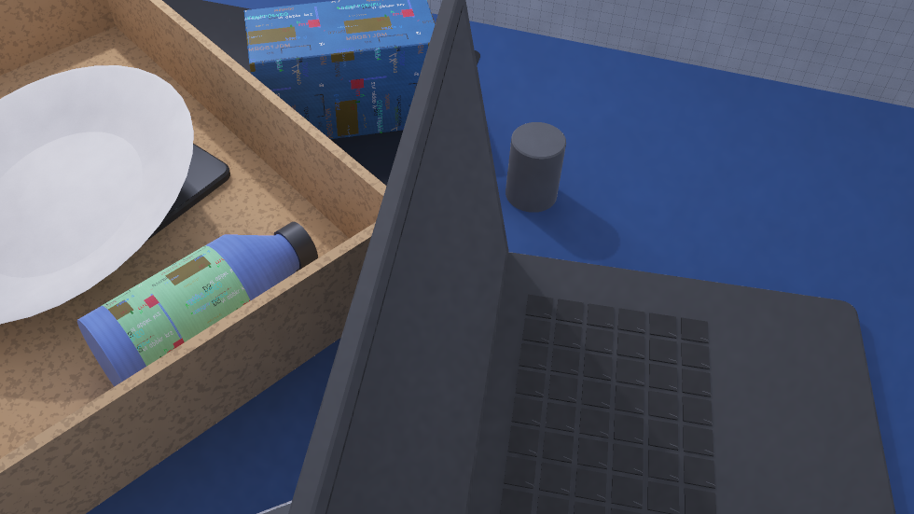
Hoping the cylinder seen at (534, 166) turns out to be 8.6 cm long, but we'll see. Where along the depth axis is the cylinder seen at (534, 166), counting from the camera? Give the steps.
True size ≈ 6.3 cm
Edges: (529, 211), (541, 122)
Size in the image = √((541 - 529)² + (211 - 122)²) = 90 px
Focal length ≈ 870 px
Depth = focal length · true size / size in the image = 870 · 6.3 / 90 = 60.9 cm
